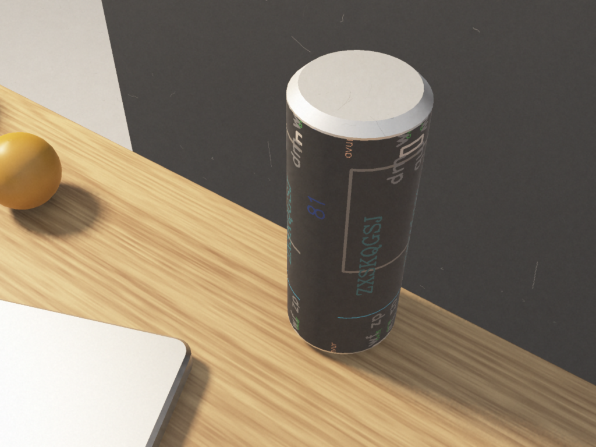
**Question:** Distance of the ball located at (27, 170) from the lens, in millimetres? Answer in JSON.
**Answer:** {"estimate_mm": 364}

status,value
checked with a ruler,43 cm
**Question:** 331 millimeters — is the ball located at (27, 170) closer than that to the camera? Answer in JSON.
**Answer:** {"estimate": false}

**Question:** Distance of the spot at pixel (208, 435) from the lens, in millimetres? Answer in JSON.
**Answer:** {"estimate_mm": 348}

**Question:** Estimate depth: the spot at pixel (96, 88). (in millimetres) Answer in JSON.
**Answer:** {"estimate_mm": 2229}

